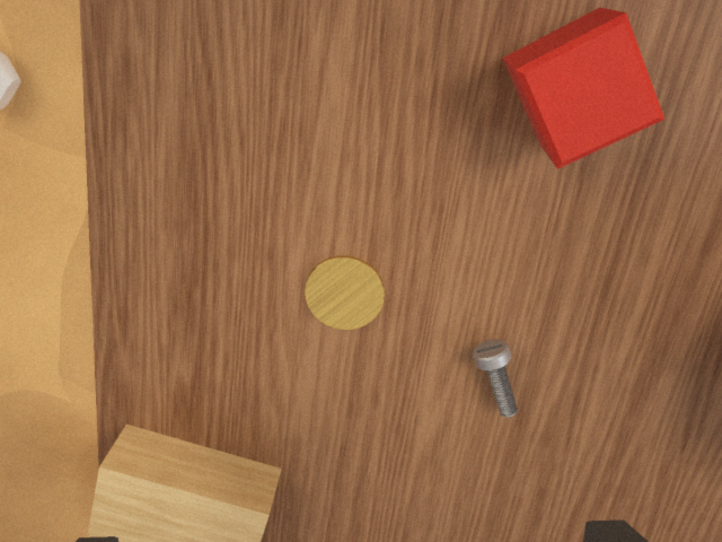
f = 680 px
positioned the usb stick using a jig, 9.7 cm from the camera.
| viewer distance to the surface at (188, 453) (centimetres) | 23.3 |
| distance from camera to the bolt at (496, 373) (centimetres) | 20.8 |
